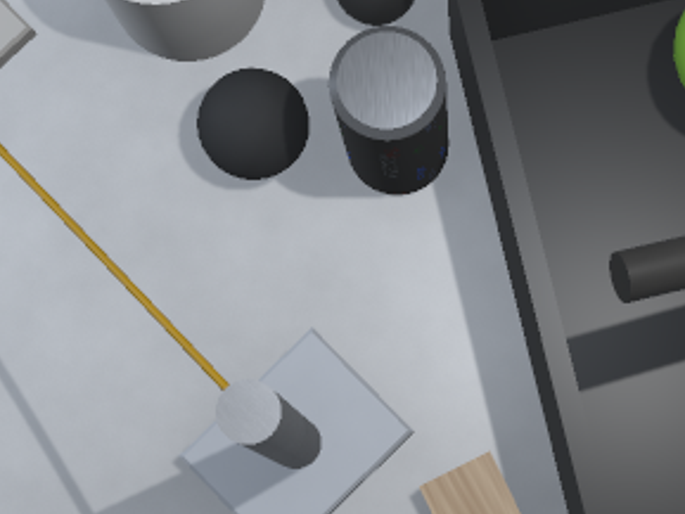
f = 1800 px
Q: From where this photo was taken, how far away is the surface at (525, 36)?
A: 0.948 m
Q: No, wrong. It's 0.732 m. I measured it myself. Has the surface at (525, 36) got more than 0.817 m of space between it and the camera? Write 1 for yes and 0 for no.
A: 0
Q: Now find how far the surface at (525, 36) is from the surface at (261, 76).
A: 0.111 m
